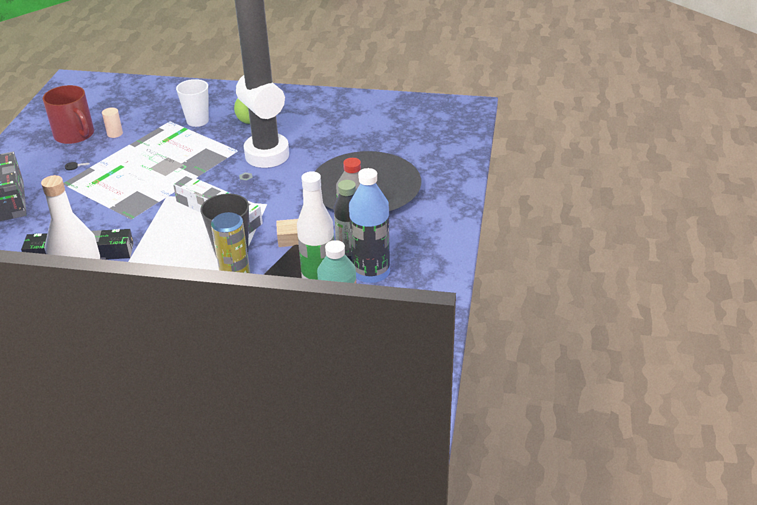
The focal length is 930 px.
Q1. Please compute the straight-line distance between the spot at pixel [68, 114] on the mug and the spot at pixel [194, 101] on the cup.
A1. My estimate is 26 centimeters.

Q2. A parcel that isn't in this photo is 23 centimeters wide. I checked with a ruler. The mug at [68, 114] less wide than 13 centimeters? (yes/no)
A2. yes

